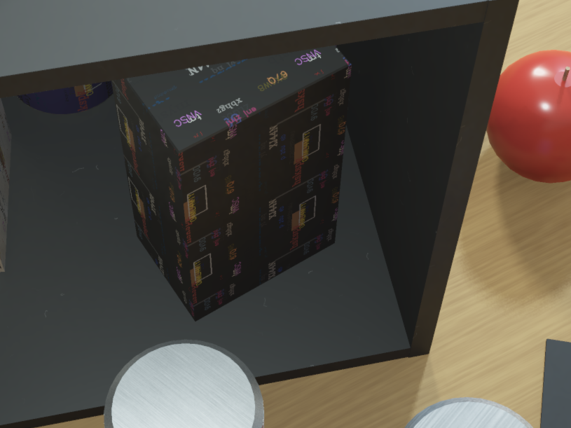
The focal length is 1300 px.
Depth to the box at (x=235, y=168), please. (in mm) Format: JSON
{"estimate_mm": 624}
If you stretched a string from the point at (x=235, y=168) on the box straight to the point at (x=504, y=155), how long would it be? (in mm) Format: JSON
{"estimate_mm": 210}
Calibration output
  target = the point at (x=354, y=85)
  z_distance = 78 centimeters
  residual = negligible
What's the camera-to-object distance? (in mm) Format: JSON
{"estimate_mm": 780}
